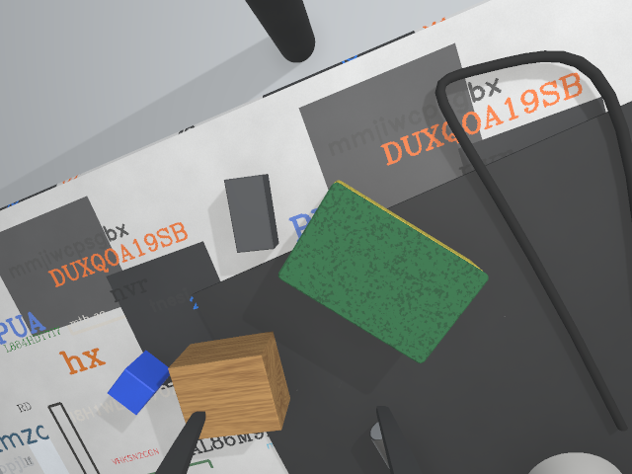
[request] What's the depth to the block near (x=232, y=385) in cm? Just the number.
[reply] 22.1
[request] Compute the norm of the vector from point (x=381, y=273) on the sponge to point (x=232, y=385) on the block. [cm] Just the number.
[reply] 11.8
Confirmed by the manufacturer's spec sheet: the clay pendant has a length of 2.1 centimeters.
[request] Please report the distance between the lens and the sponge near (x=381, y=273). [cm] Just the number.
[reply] 19.7
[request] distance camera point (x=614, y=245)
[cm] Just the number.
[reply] 21
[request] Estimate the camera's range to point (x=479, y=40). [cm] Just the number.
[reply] 19.8
